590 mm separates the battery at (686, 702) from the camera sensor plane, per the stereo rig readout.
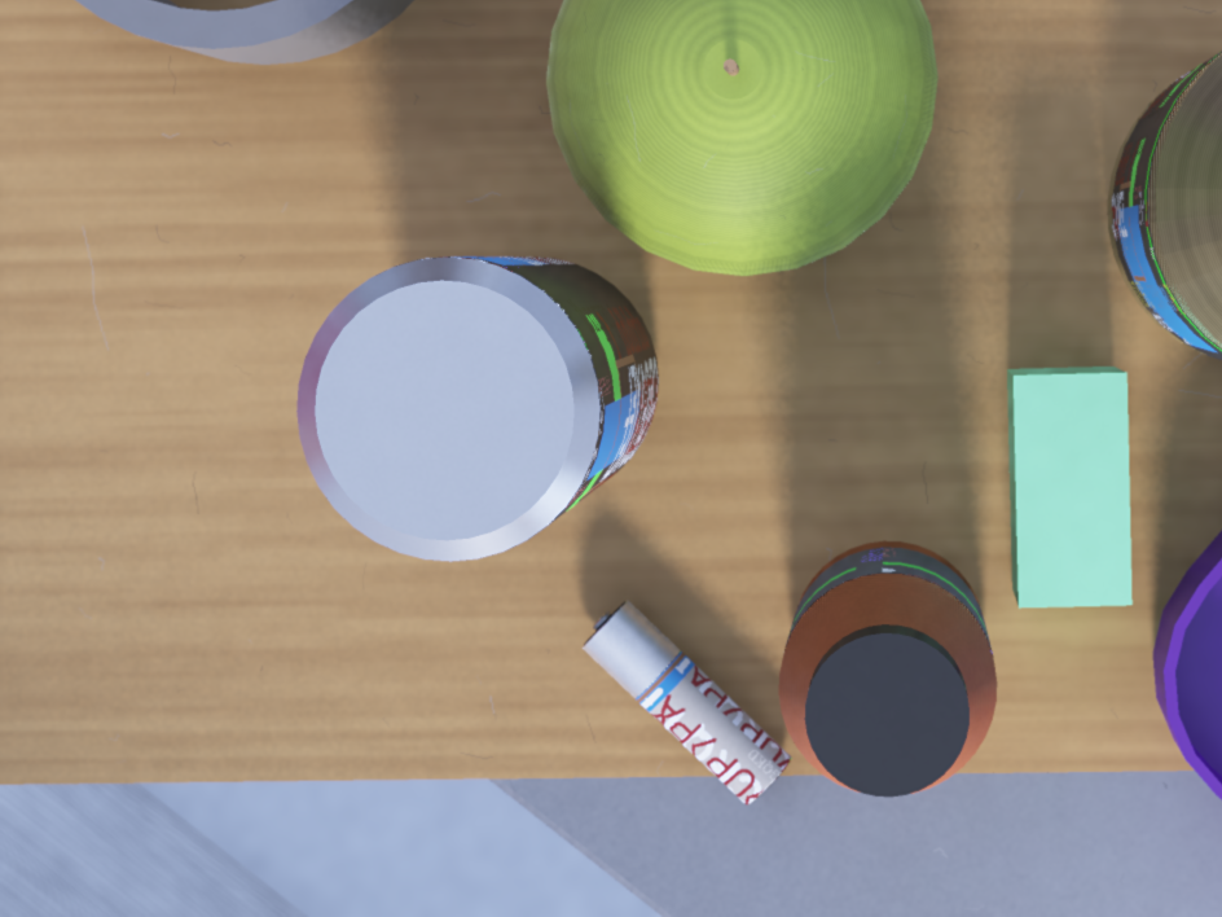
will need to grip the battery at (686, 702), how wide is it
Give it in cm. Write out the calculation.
Distance from the camera = 59.0 cm (given)
Edges: (662, 725), (707, 678)
Span in pixels = √((707 − 662)² + (725 − 678)²) = 65 px
Focal length ≈ 2920 px
Physical span = distance from the camera × span in pixels ÷ focal length = 59.0 × 65 ÷ 2920 = 1.3 cm
